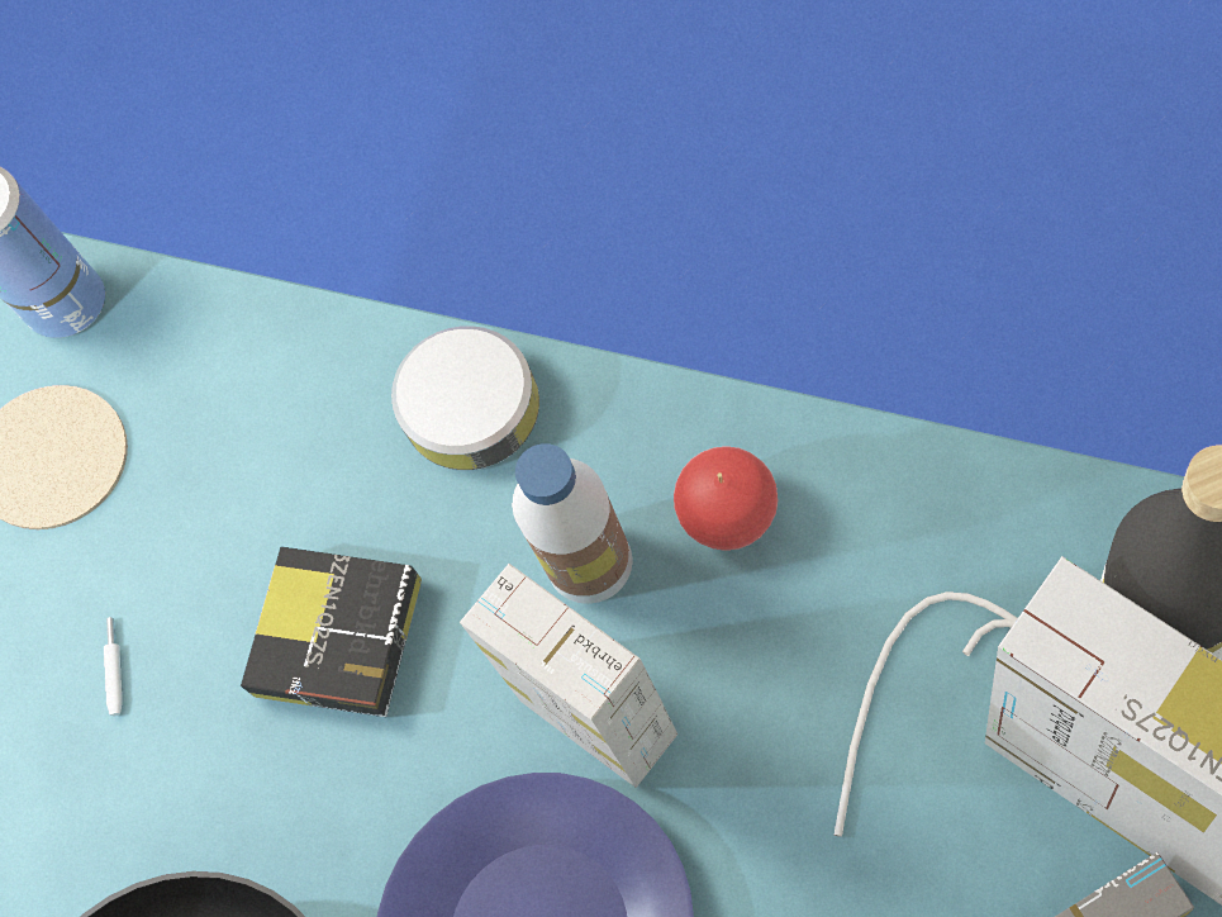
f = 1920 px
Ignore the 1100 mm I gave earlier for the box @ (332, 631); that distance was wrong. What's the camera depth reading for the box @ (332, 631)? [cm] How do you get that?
True size ~ 8.6 cm
Edge pixels: (261, 613), (402, 649)
Apparent size = sqrt((402 - 261)**2 + (649 - 613)**2) = 146 px
Distance from the camera = focal length * true size / apparent size = 1920 * 8.6 / 146 = 113.1 cm
